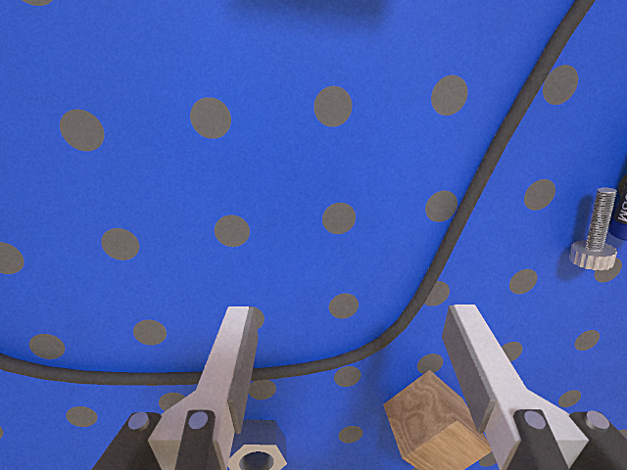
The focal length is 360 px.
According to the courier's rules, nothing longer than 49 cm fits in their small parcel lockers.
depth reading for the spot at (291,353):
21 cm.
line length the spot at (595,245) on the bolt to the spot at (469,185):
8 cm.
